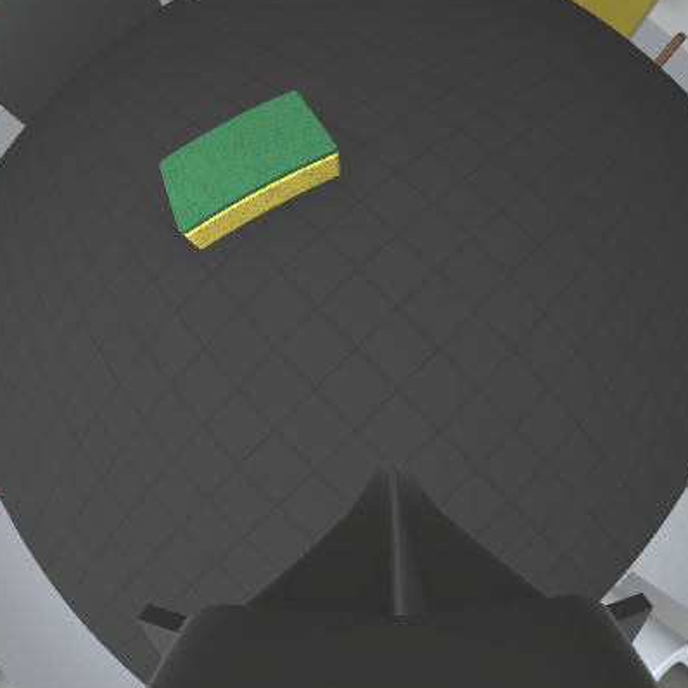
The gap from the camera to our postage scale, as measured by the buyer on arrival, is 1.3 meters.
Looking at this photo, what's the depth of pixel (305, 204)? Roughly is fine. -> The distance between the lens and pixel (305, 204) is 0.23 meters.
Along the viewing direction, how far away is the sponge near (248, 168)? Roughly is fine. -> The sponge near (248, 168) has a depth from the camera of 0.2 meters.
